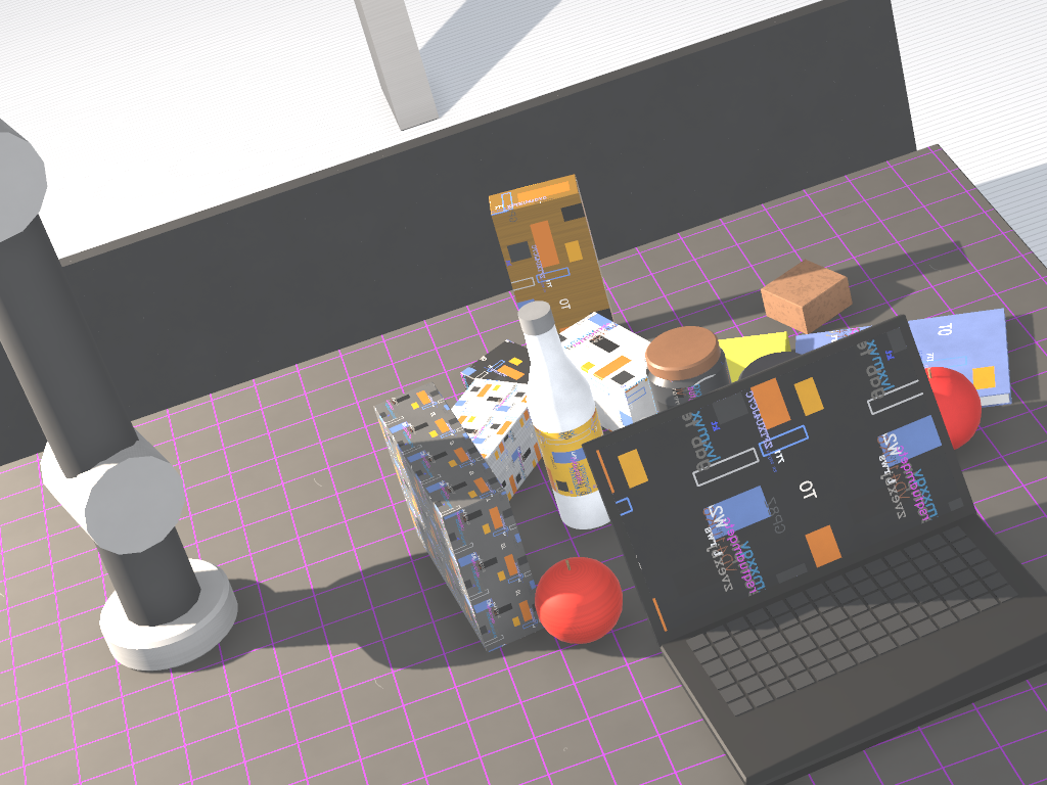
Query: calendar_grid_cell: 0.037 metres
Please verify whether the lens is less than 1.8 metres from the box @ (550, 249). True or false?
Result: False.
